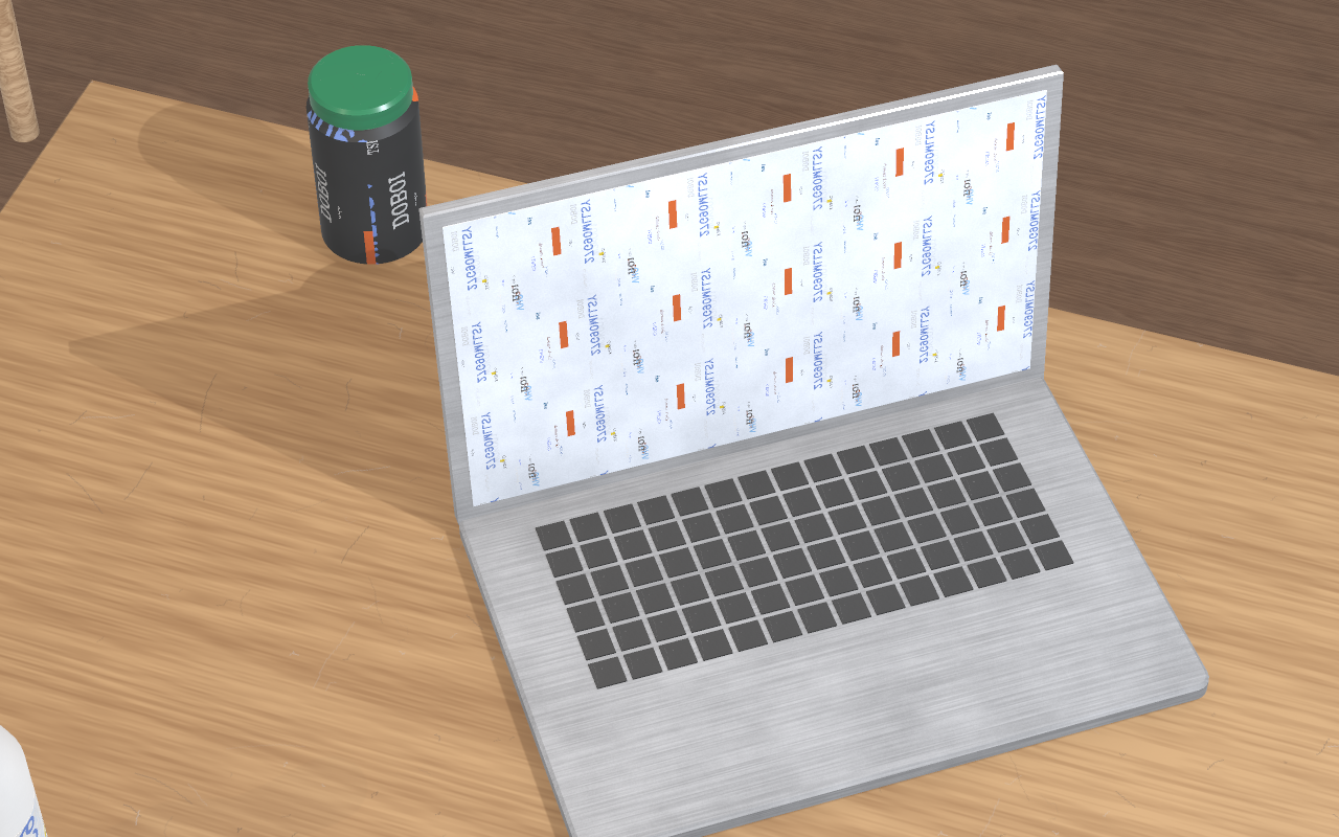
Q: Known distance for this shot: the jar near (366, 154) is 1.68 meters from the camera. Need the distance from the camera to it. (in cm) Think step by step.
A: Distance from the camera ≈ 168.0 cm (given)
So the depth is 168.0 cm.
